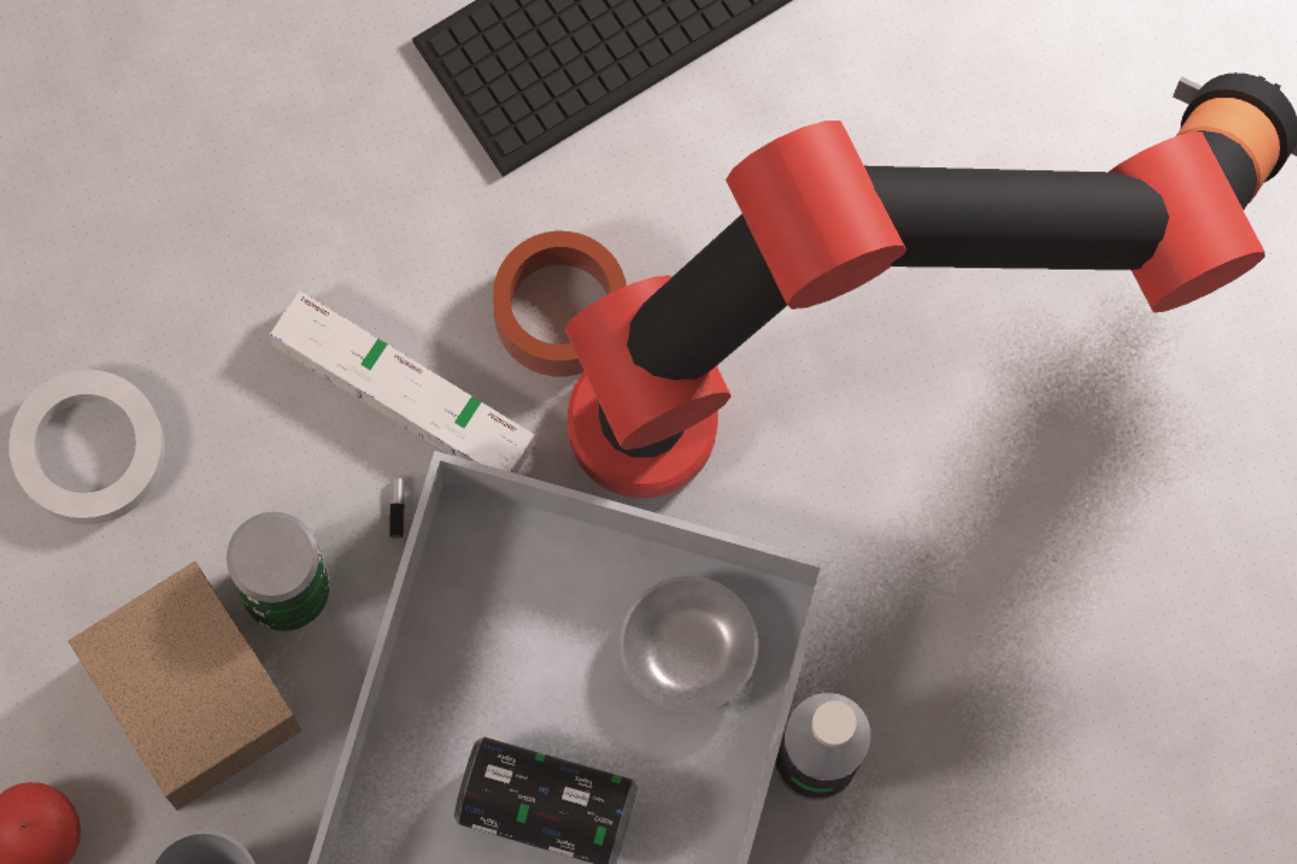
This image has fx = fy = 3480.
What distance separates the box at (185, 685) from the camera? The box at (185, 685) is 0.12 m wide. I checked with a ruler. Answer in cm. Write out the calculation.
Actual size ~ 12.0 cm (as stated)
Endpoints: (122, 725), (249, 645)
Size in pixels = sqrt((249 - 122)**2 + (725 - 645)**2) = 150 px
Depth = focal length * actual size / size in pixels = 3480 * 12.0 / 150 = 278.4 cm
